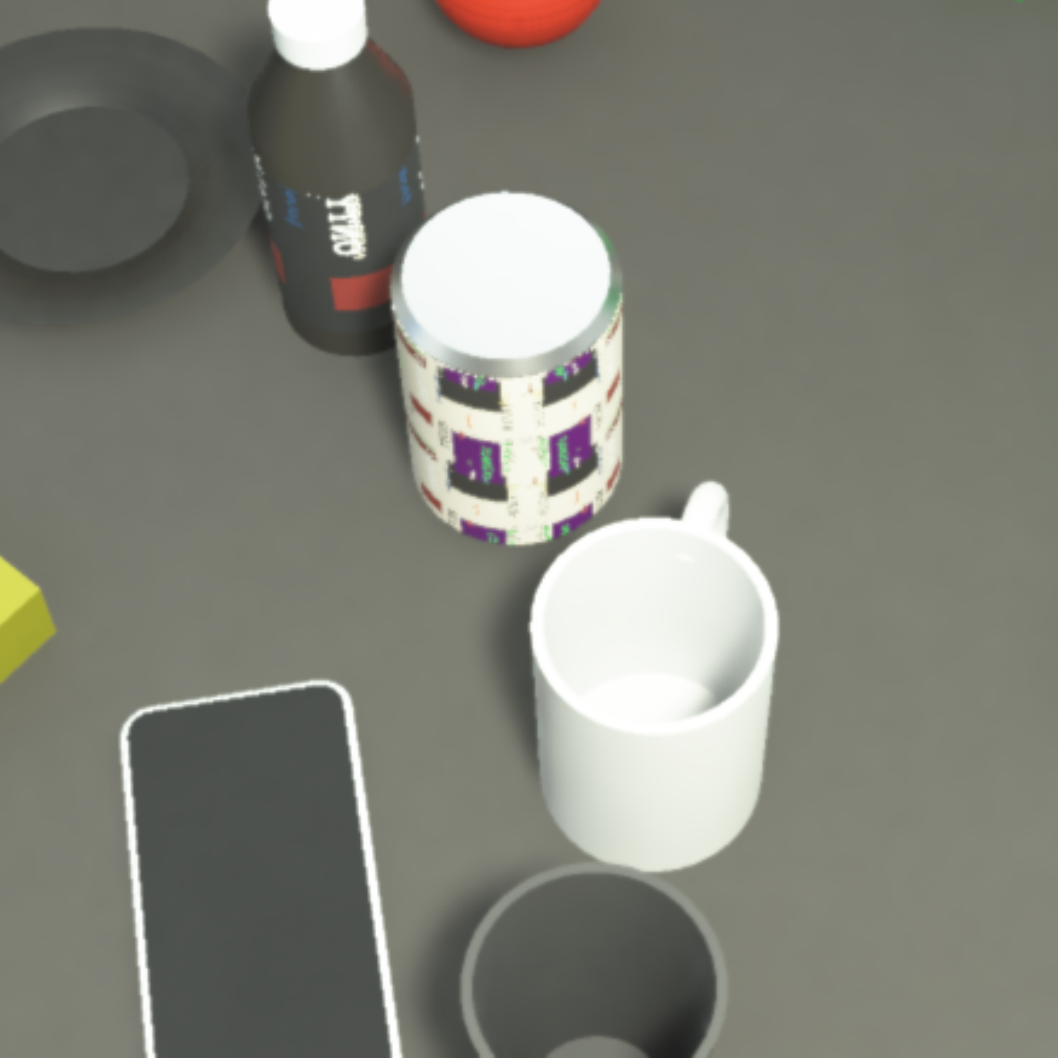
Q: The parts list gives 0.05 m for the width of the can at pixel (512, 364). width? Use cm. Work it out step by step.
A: Physical size ≈ 5.0 cm (your figure)
No estimate is needed, so the answer is 5.0 cm.
